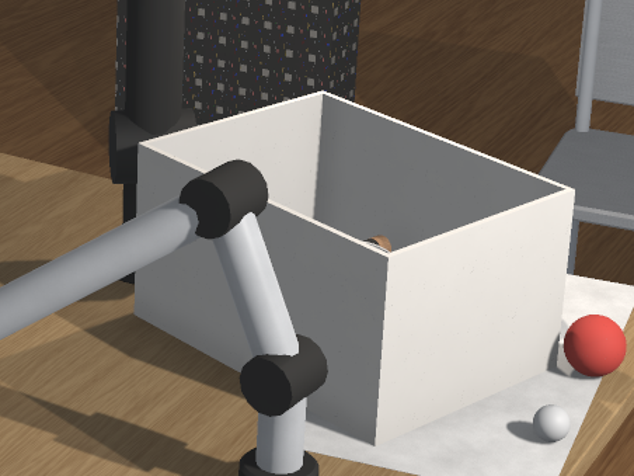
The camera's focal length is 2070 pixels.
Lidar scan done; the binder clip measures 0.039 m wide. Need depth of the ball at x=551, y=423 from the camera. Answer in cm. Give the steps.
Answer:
Real span: about 3.8 cm
Endpoints: (533, 423), (570, 423)
Span in pixels = 570 - 533 = 37 px
Depth = focal length * real span / span in pixels = 2070 * 3.8 / 37 = 212.6 cm
